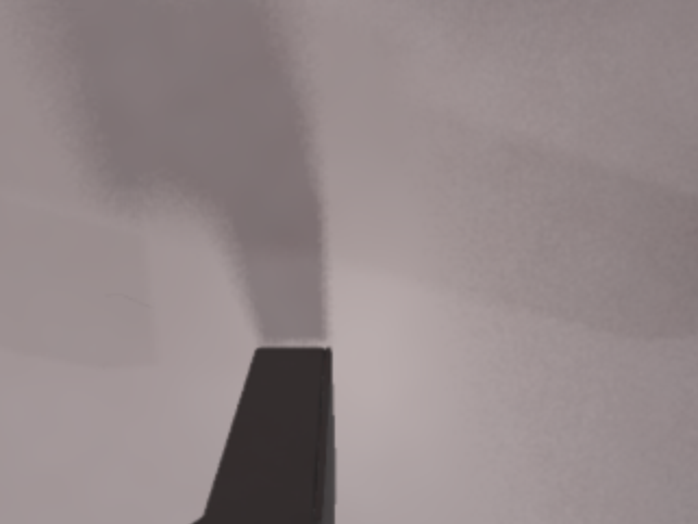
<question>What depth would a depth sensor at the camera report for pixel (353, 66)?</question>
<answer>11.3 centimeters.</answer>
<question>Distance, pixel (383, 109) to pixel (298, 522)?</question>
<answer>5.4 centimeters.</answer>
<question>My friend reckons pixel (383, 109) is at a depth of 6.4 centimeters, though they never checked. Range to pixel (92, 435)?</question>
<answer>13.8 centimeters.</answer>
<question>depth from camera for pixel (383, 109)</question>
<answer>11.6 centimeters.</answer>
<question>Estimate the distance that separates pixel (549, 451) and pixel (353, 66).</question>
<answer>6.8 centimeters.</answer>
